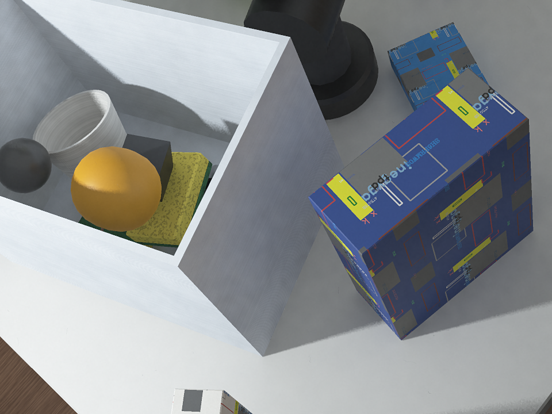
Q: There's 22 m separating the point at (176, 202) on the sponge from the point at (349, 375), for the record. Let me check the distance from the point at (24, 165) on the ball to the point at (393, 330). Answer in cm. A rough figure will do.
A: 36 cm
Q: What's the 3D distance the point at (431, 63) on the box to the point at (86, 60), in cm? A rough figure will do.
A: 34 cm
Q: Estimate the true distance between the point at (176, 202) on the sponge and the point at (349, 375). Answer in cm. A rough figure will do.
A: That 22 m doesn't fit this picture. I'd estimate 22 cm.
